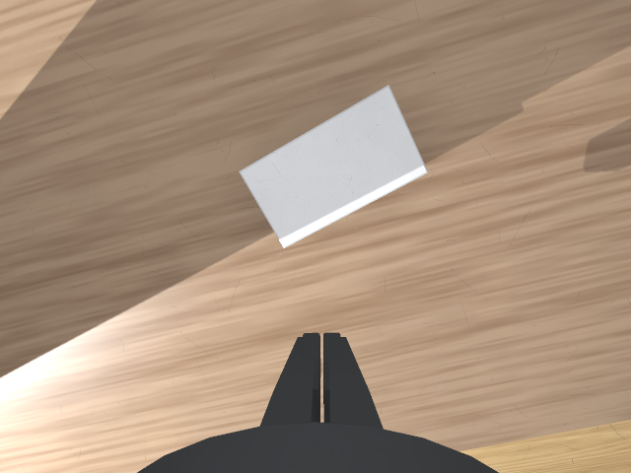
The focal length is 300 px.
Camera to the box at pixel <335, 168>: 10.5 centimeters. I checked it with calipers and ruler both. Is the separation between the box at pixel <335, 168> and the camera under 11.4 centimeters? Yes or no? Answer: yes
